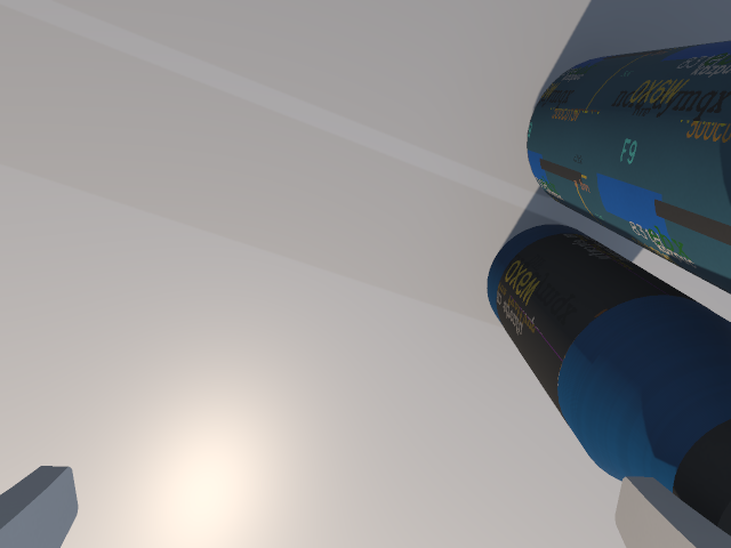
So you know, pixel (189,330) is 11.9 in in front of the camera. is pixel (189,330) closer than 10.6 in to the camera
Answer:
no
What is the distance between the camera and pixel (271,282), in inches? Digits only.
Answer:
11.6
